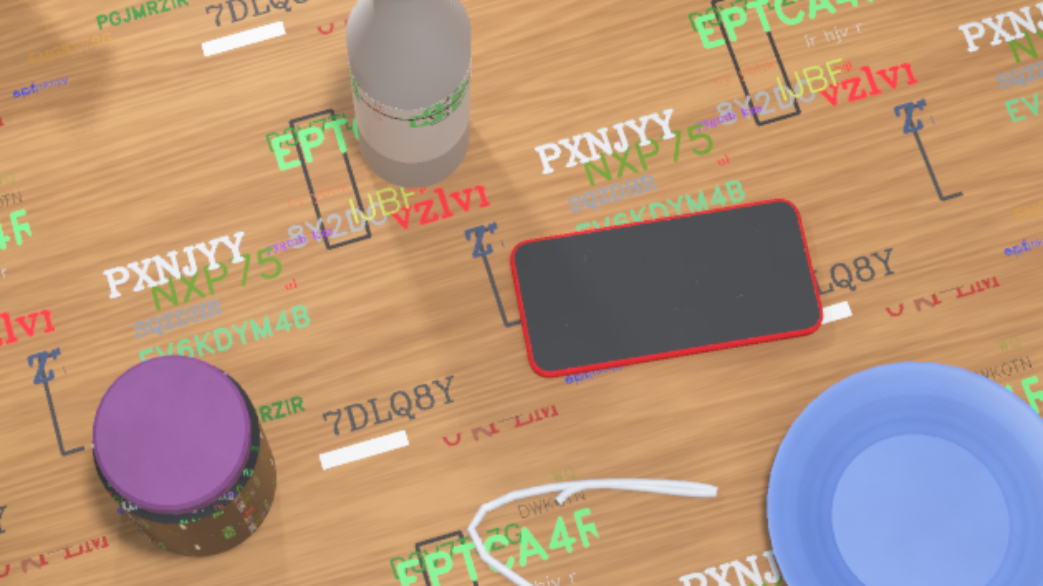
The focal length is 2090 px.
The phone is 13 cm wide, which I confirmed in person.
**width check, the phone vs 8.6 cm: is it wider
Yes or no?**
Yes.

